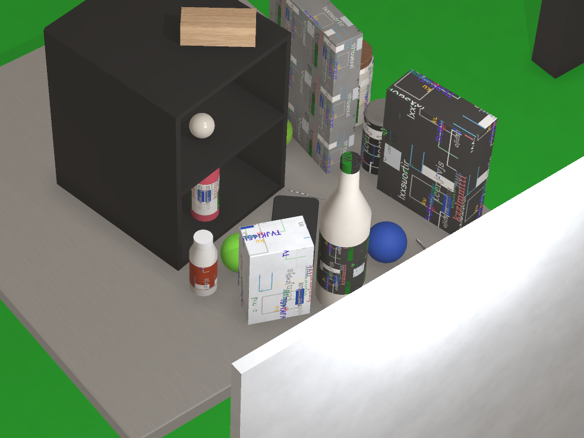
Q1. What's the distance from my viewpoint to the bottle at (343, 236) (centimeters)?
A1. 272cm.

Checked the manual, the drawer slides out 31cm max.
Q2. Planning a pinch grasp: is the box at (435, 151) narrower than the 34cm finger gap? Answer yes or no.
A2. Yes.

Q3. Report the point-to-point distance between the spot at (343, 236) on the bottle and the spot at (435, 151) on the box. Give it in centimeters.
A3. 25cm.

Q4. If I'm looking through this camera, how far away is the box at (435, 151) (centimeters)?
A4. 286cm.

